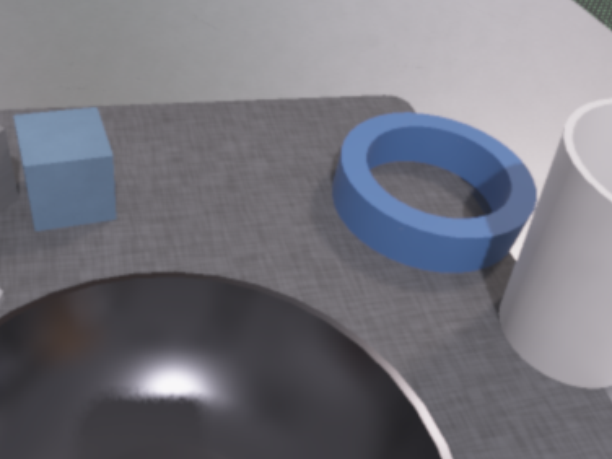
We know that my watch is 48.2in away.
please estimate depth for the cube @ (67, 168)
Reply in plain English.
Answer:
About 11.5in from the camera.
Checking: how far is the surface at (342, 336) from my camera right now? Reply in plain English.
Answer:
Maybe 9.5in.
